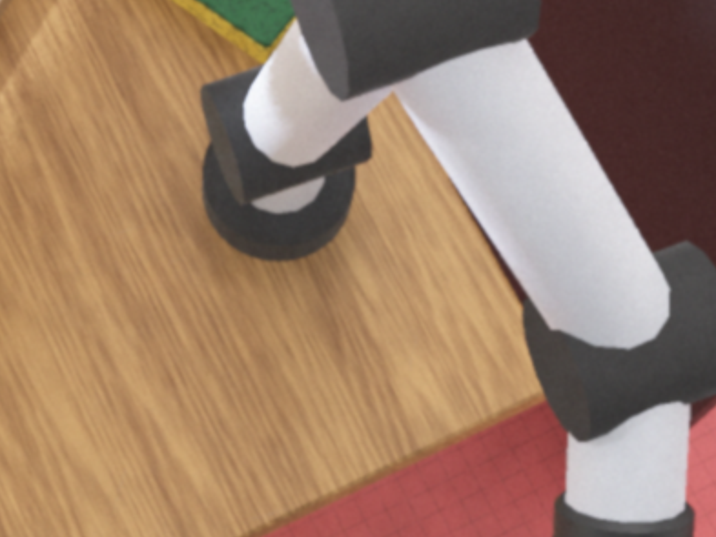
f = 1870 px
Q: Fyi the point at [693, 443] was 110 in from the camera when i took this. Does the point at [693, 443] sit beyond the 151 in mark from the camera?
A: no
